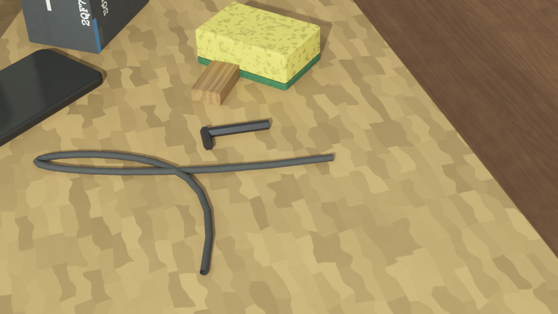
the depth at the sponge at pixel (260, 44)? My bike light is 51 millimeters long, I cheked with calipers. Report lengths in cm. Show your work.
Physical size ≈ 10.0 cm
Endpoints: (197, 28), (316, 62)
Size in pixels = √((316 − 197)² + (62 − 28)²) = 124 px
Focal length ≈ 910 px
Distance = focal length × physical size ÷ size in pixels = 910 × 10.0 ÷ 124 = 73.4 cm
